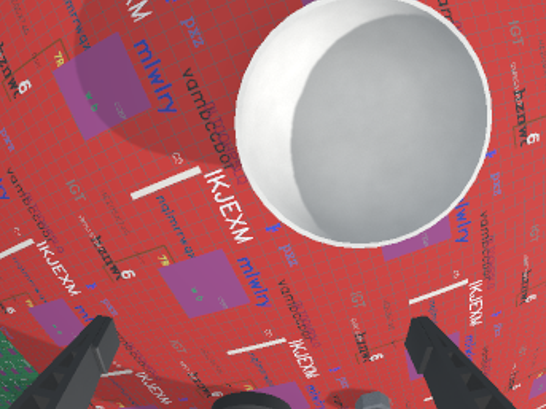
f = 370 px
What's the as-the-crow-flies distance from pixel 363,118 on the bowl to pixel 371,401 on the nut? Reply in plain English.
About 0.282 meters, straight-line.
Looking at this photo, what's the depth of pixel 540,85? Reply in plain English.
Depth: 0.205 meters.
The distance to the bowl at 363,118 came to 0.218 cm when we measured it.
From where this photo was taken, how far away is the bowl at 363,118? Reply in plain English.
About 0.218 meters, going by the photo. Is 0.218 cm a typo?
